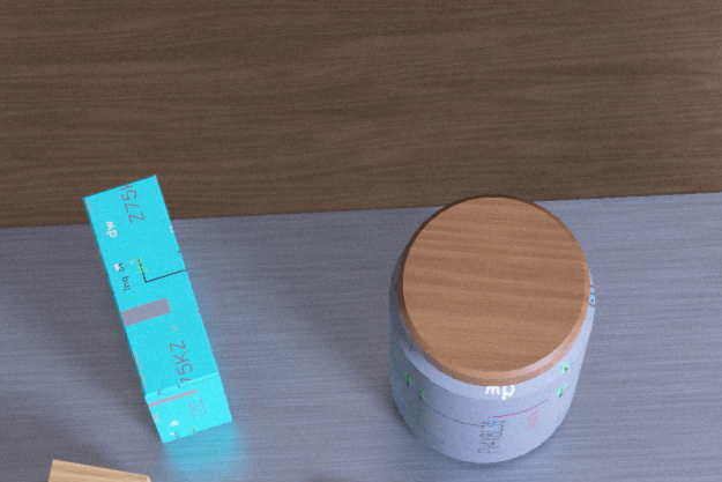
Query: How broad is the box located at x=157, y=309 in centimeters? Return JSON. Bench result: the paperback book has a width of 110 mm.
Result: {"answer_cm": 2.8}
